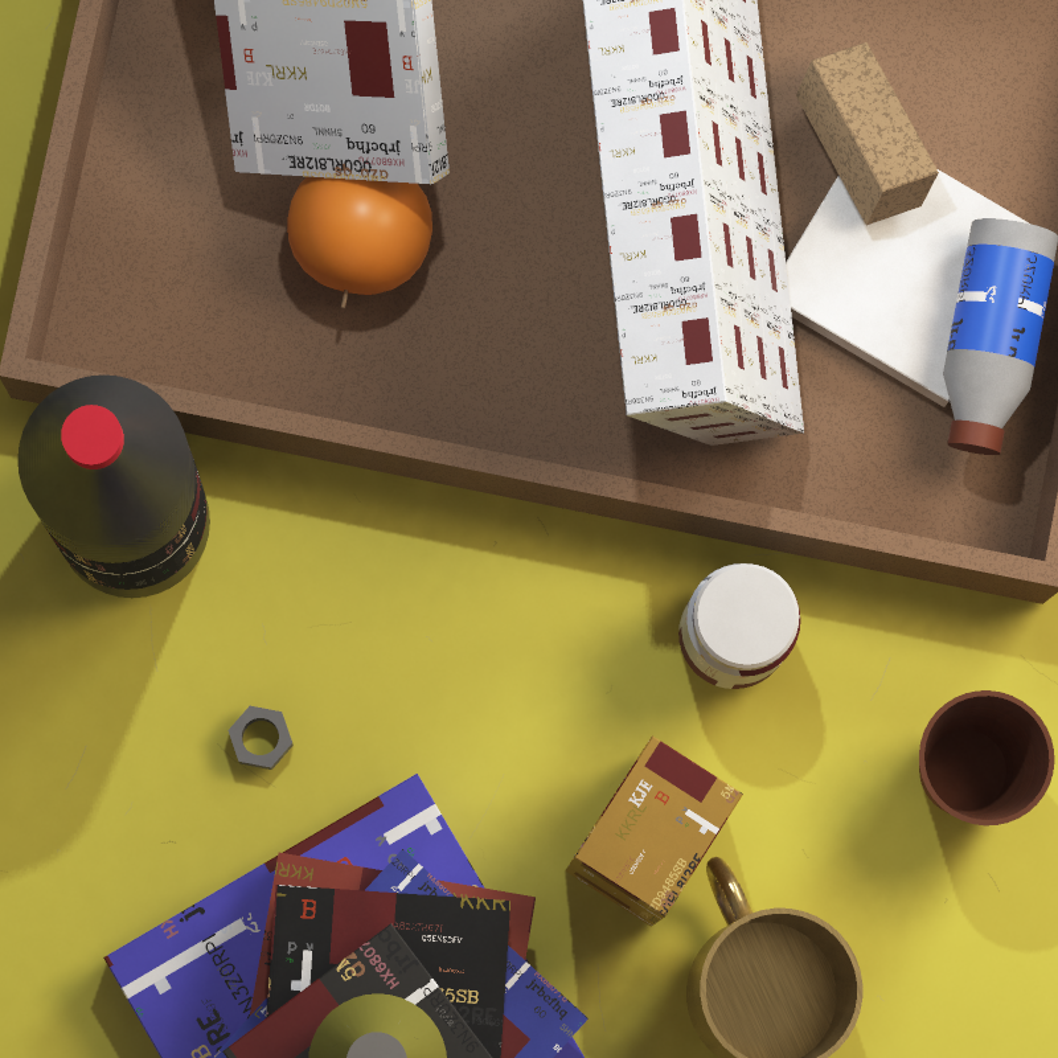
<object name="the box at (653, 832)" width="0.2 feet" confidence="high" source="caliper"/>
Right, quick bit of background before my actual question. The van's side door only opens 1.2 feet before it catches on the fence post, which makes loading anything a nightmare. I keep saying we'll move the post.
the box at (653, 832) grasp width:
0.2 feet
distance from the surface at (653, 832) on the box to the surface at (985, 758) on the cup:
0.8 feet
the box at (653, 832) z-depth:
7.6 feet
